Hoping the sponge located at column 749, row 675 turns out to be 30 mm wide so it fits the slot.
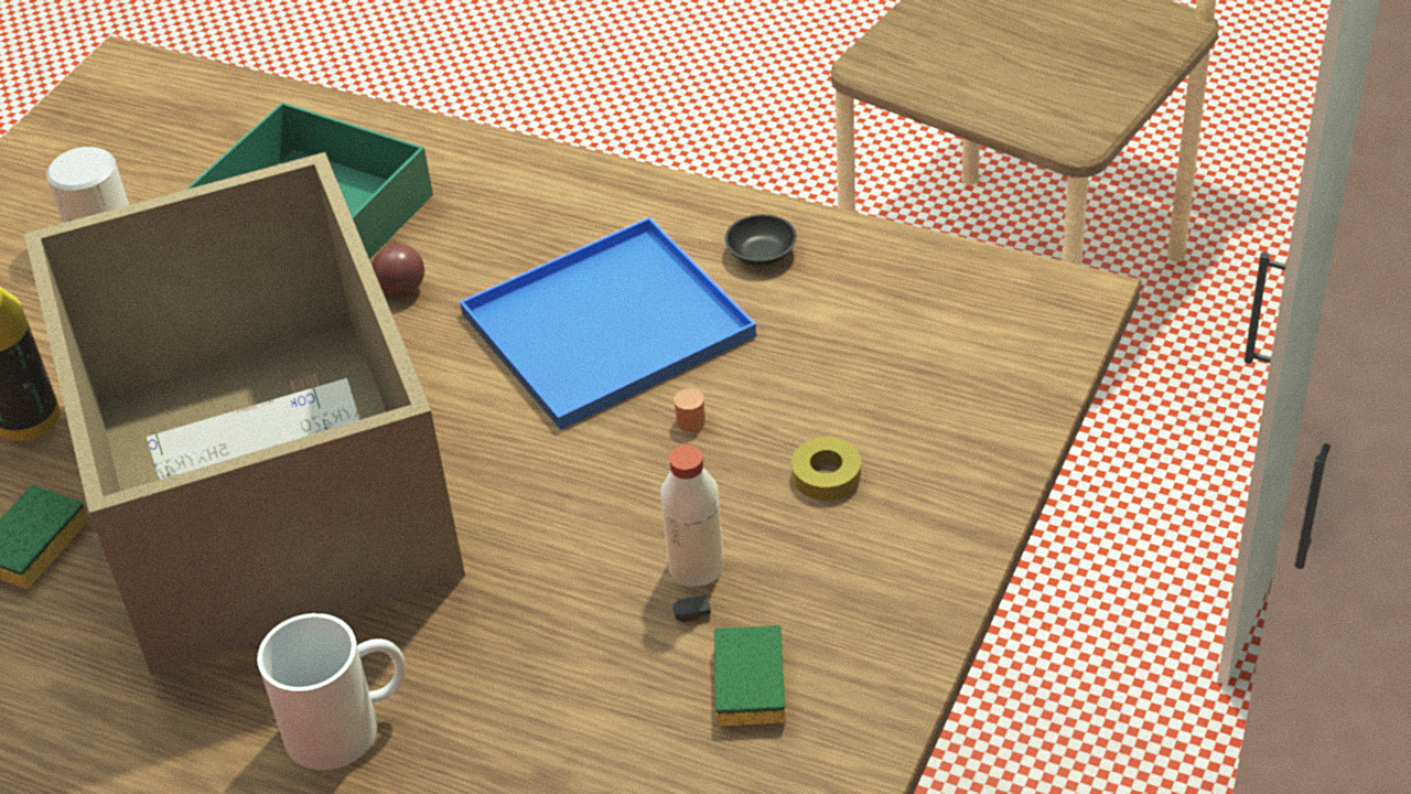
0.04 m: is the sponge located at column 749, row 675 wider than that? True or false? True.
